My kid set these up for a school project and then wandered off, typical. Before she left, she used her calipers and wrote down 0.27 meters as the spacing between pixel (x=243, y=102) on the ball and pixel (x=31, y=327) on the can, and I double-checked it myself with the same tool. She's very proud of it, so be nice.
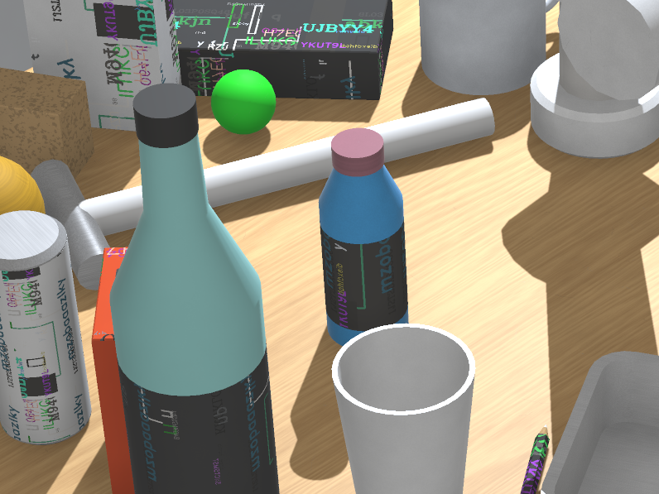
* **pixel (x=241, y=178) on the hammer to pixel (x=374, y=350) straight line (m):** 0.25
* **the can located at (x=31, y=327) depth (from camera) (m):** 1.25
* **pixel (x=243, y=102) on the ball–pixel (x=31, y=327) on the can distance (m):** 0.27
